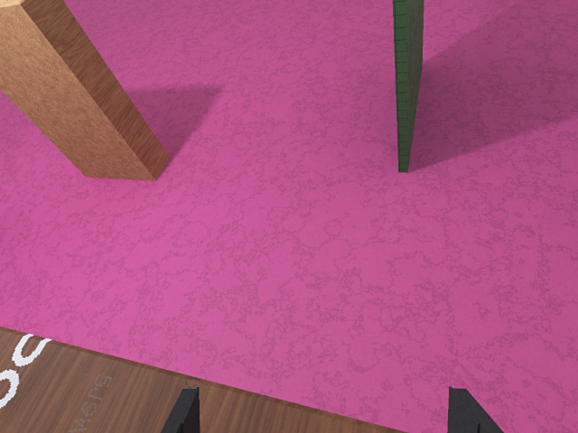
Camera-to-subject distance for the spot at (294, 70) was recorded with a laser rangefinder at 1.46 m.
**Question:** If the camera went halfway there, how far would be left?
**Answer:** 0.73 m

